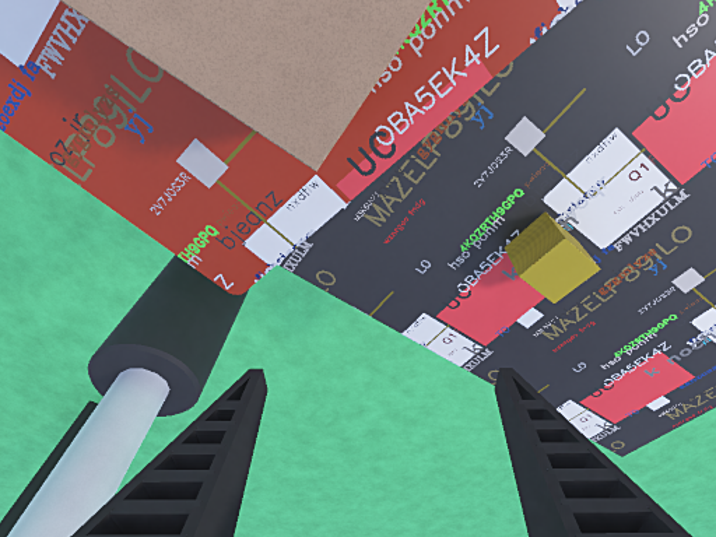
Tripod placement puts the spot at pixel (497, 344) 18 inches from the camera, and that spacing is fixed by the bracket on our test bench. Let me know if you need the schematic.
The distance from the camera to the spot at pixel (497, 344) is 18 inches.
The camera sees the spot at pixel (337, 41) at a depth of 7.4 inches.
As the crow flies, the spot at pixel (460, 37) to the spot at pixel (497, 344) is 12.7 inches.
